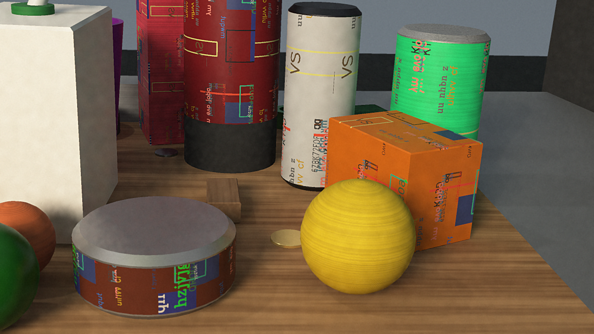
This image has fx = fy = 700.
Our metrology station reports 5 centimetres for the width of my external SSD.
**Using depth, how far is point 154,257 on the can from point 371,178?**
16.1 centimetres

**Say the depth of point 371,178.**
44.2 centimetres

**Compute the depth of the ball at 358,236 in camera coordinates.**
34.8 centimetres

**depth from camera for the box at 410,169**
41 centimetres

